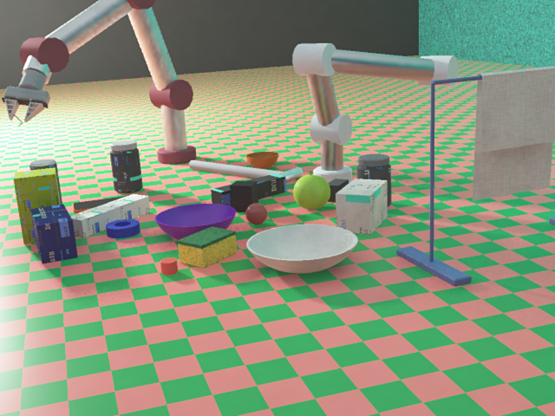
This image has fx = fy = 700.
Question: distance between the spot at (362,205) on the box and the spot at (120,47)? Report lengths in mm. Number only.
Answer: 3695

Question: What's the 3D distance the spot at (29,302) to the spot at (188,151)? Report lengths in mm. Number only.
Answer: 968

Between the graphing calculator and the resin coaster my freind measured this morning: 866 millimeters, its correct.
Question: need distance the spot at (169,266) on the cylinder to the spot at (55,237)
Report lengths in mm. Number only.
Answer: 234

